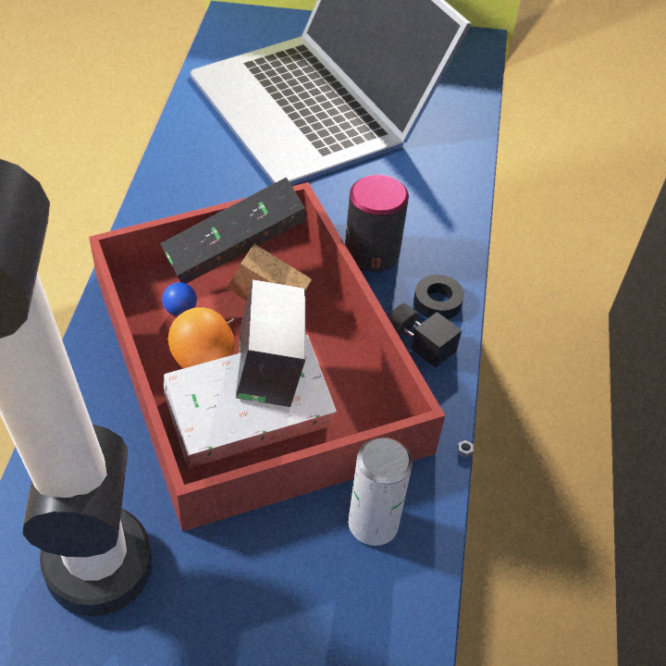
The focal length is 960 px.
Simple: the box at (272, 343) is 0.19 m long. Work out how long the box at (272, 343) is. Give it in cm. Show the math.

True size ≈ 19.0 cm (your figure)
No estimate is needed, so the answer is 19.0 cm.
